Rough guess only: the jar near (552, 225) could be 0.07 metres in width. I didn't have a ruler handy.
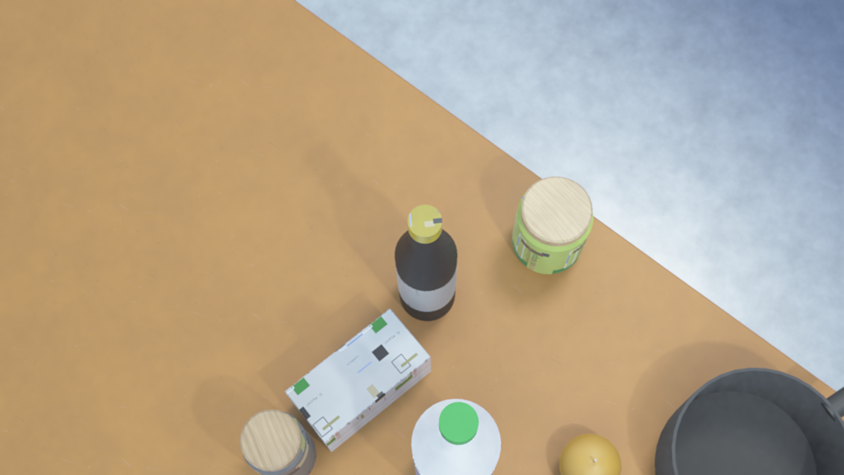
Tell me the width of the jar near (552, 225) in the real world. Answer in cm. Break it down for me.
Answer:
Distance from the camera ~ 104.6 cm
Opposite edges: (516, 217), (589, 233)
Size in the image = sqrt((589 - 516)**2 + (233 - 217)**2) = 75 px
Focal length ~ 1040 px
True size = distance from the camera * size in the image / focal length = 104.6 * 75 / 1040 = 7.5 cm
